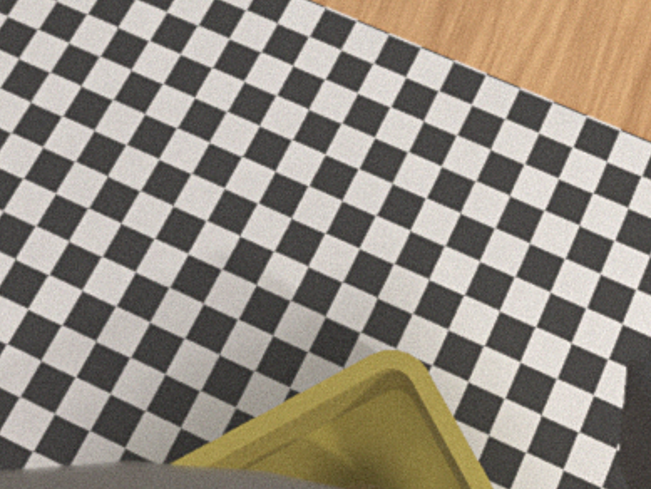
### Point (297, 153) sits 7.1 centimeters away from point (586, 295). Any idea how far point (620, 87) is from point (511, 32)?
The segment joining point (620, 87) and point (511, 32) has a length of 2.8 centimeters.

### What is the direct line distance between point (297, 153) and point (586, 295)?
From point (297, 153) to point (586, 295) it is 7.1 centimeters.

